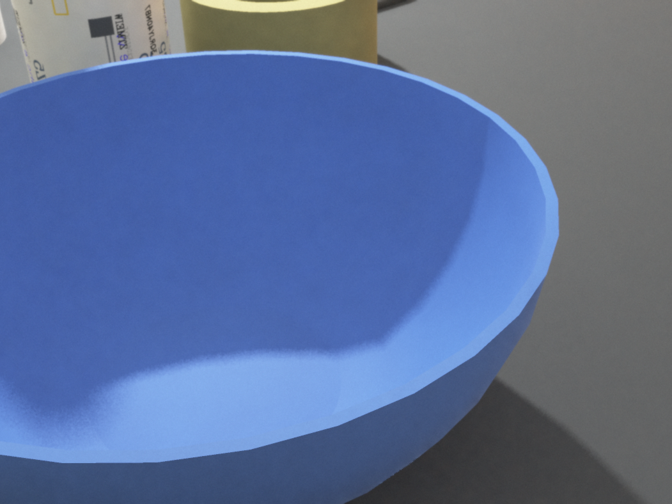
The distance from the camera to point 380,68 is 30 centimetres.
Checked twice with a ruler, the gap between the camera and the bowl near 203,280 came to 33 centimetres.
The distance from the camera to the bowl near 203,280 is 33 centimetres.
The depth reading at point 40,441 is 26 centimetres.
